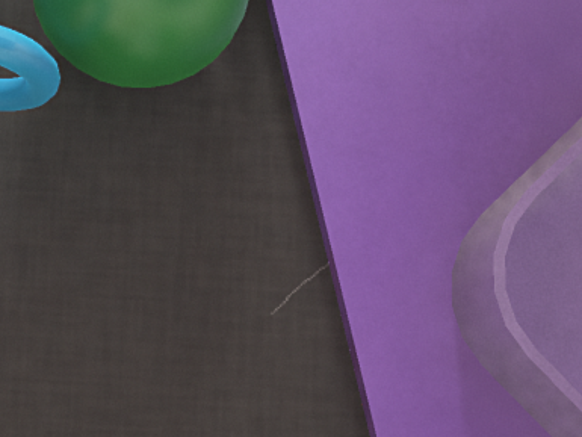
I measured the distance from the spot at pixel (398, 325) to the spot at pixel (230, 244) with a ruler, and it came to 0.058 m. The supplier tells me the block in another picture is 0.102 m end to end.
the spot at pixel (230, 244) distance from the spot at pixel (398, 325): 0.058 m
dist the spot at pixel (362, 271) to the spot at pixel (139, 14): 0.112 m
